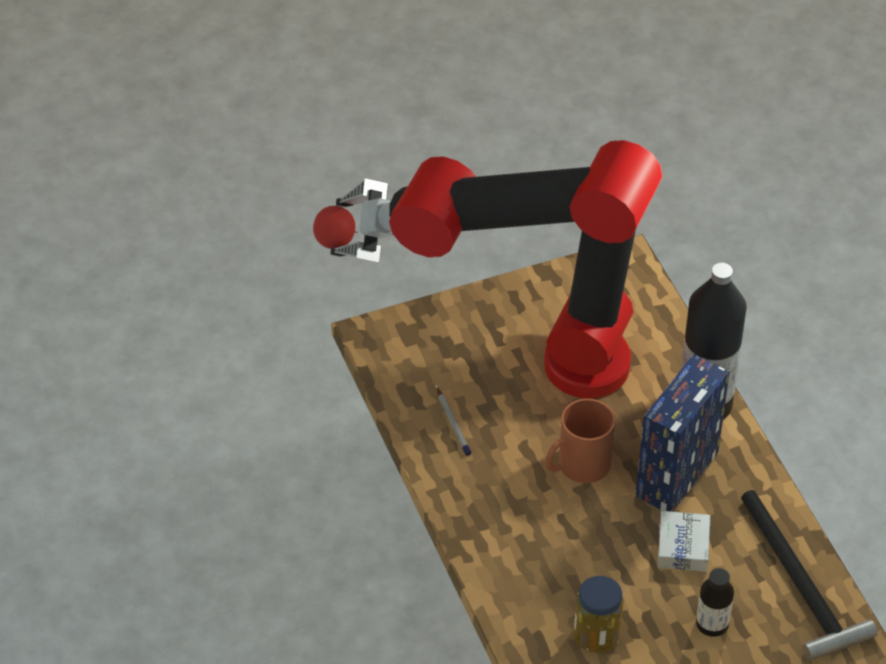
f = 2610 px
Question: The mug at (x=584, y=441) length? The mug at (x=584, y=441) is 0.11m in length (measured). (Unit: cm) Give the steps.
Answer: True span = 11.0 cm (your figure)
So the length is 11.0 cm.
